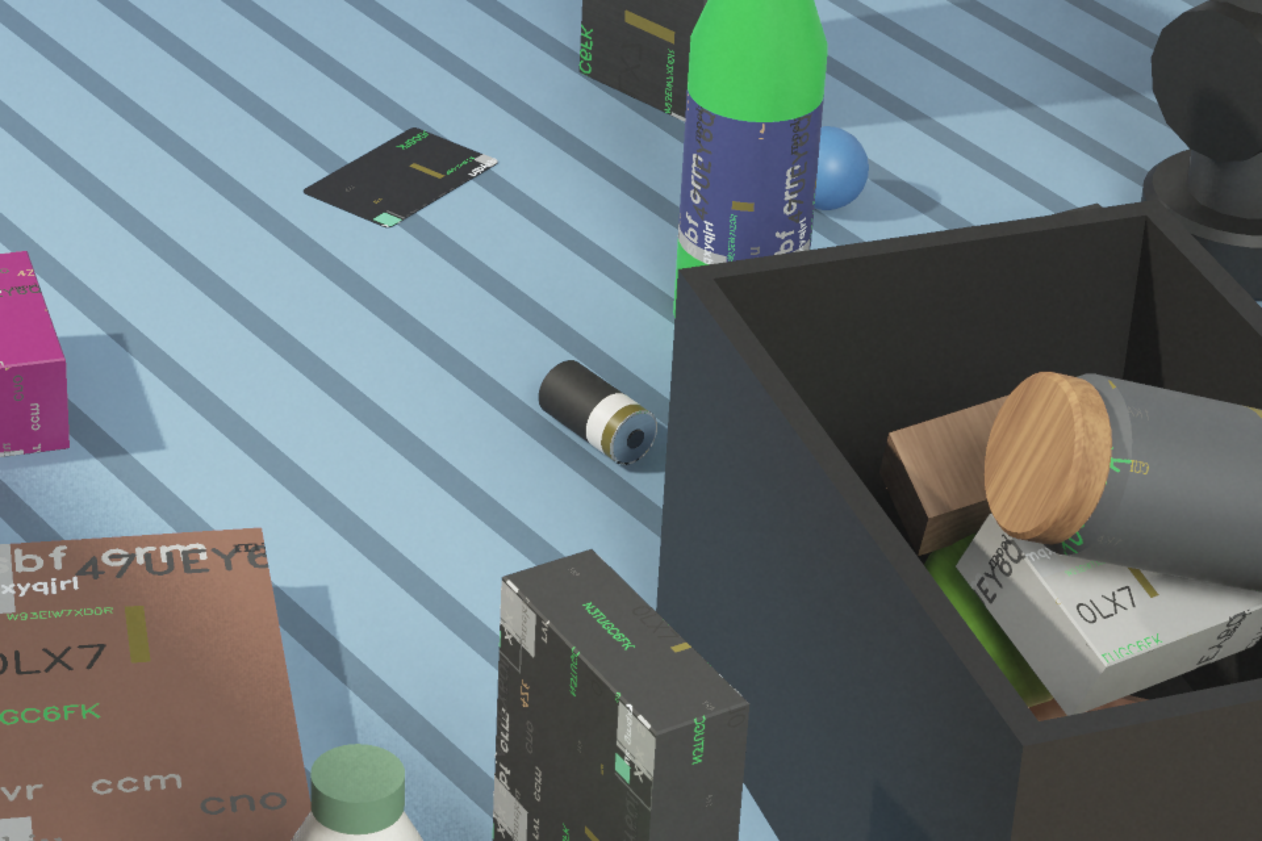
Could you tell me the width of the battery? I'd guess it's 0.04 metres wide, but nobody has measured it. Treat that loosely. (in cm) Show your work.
Depth ≈ 154.8 cm
Edges: (580, 436), (615, 387)
Apparent span = √((615 - 580)² + (436 - 387)²) = 60 px
Focal length ≈ 3640 px
Actual span = depth · apparent span / focal length = 154.8 · 60 / 3640 = 2.6 cm
